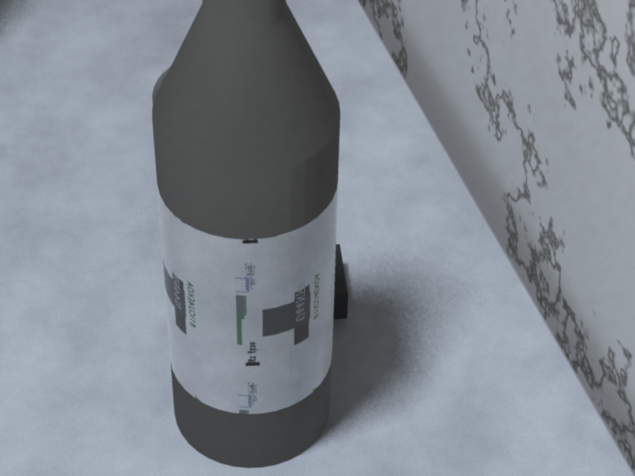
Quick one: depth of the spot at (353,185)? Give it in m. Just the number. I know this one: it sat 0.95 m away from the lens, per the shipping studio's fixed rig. 0.95
